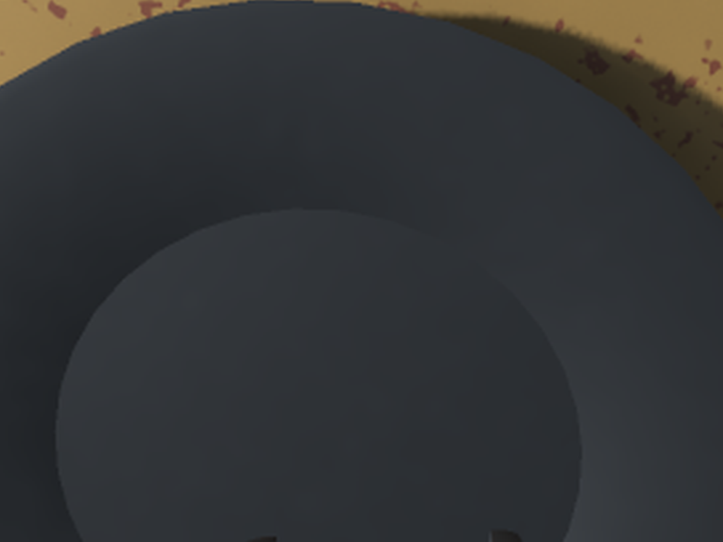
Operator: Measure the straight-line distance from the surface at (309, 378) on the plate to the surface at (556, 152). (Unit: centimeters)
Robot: approximately 7.2 centimetres
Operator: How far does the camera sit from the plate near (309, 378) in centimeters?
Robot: approximately 20.5 centimetres
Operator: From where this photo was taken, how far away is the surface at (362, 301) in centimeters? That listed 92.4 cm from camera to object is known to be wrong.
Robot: approximately 19.7 centimetres
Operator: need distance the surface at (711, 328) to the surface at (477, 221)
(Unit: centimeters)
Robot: approximately 5.1 centimetres
